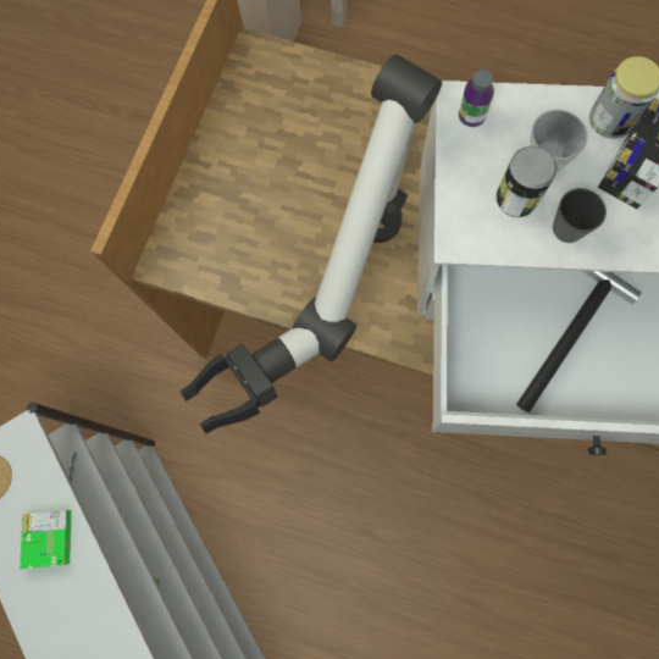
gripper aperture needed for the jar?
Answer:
2.7 inches
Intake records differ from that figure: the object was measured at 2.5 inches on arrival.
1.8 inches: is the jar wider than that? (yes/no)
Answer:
Yes
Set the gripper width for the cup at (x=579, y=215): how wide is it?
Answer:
2.6 inches
